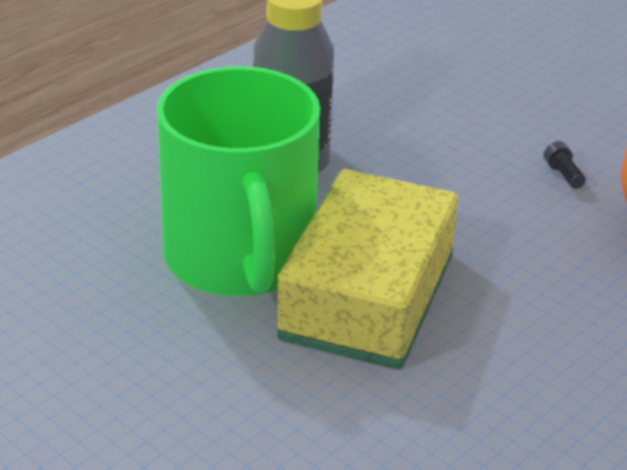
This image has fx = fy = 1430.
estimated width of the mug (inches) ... 3.1
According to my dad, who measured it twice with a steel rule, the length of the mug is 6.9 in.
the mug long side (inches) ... 6.9
